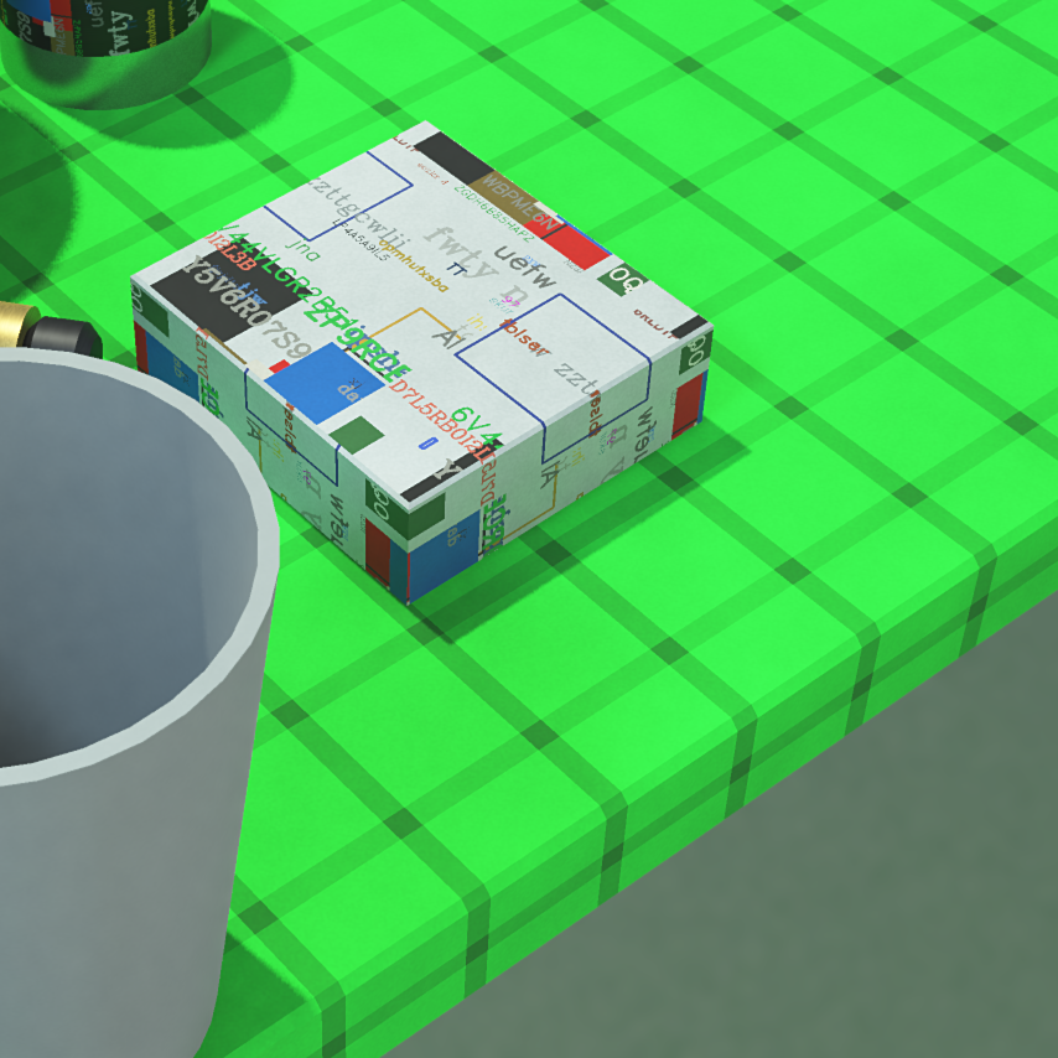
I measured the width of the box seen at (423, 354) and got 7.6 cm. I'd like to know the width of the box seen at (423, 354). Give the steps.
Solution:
Real span = 7.6 cm (your figure)
No estimate is needed, so the answer is 7.6 cm.
